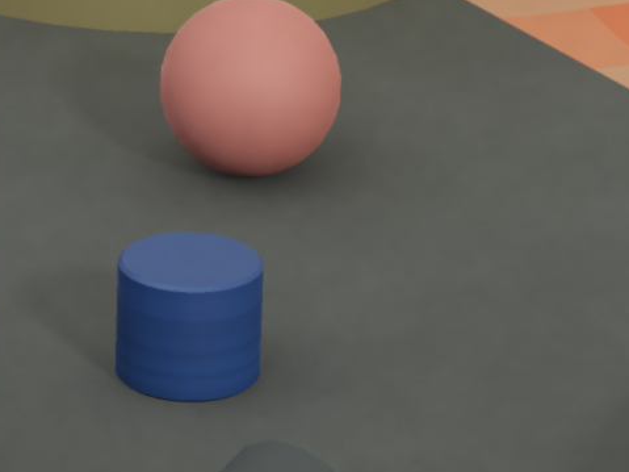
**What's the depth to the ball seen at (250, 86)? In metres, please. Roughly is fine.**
around 1.15 m

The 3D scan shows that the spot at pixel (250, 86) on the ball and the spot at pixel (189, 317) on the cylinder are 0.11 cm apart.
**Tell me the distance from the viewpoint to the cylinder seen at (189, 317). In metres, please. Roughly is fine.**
around 1.05 m

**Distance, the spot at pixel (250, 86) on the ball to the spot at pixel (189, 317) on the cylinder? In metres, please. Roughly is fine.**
I think there's been a mix-up: it looks like 0.11 m, not 0.11 cm.

